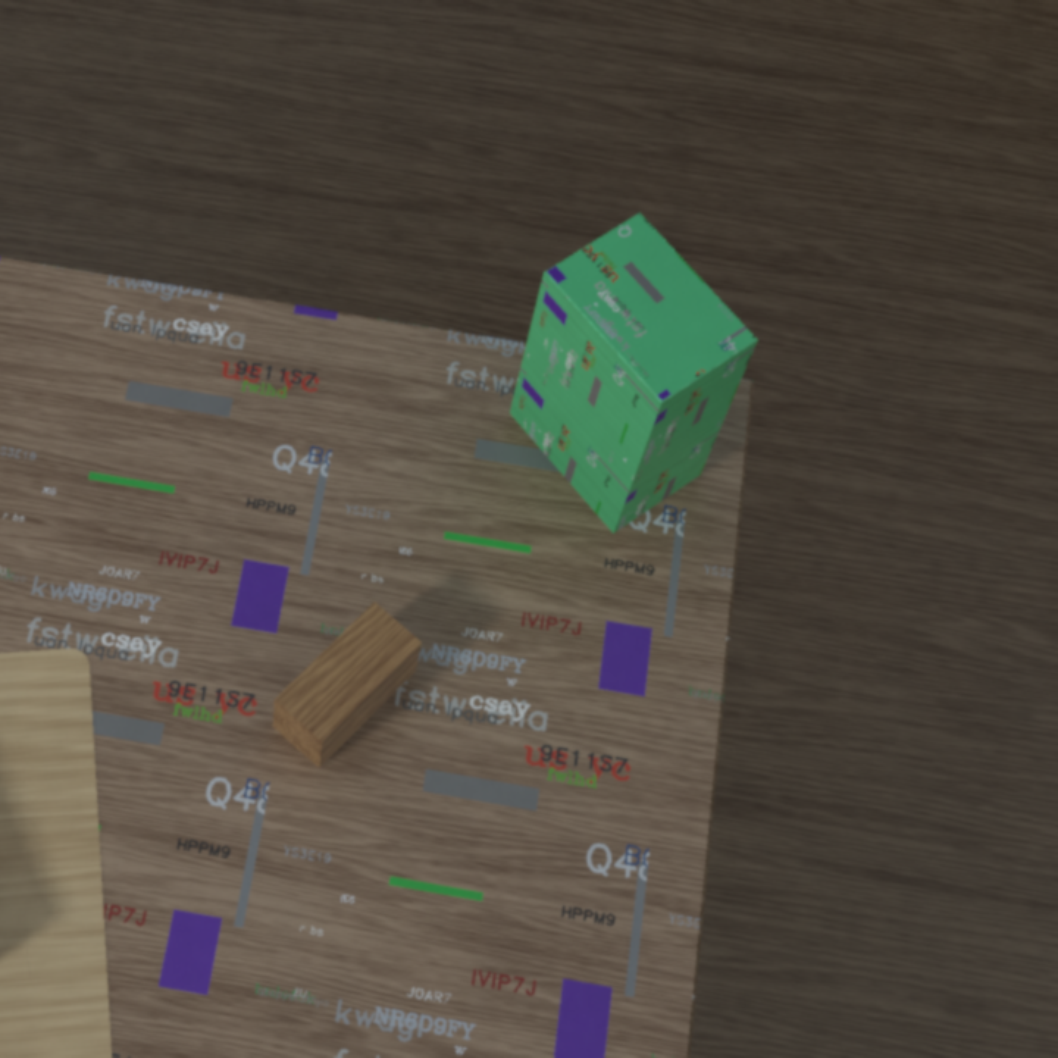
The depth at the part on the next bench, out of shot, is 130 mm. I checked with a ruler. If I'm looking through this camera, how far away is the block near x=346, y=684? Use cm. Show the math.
True size ≈ 8.7 cm
Endpoints: (289, 740), (404, 625)
Apparent size = √((404 − 289)² + (740 − 625)²) = 163 px
Focal length ≈ 2240 px
Depth = focal length × true size ÷ apparent size = 2240 × 8.7 ÷ 163 = 119.6 cm
